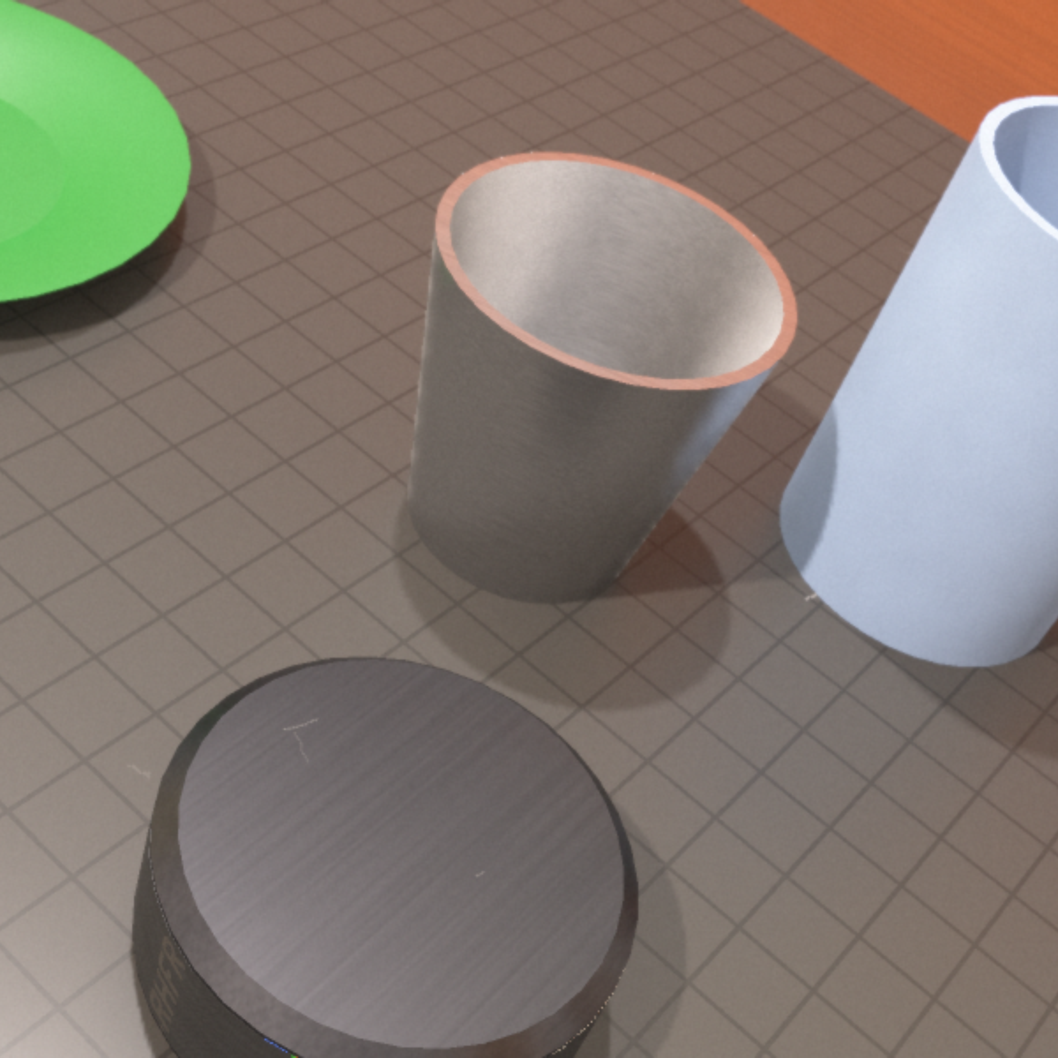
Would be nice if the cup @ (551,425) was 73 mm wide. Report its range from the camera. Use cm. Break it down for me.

Physical size ≈ 6.8 cm
Edges: (422, 365), (750, 398)
Apparent size = sqrt((750 - 422)^2 + (398 - 365)^2) = 330 px
Focal length ≈ 1680 px
Distance = focal length * physical size / apparent size = 1680 * 6.8 / 330 = 34.6 cm
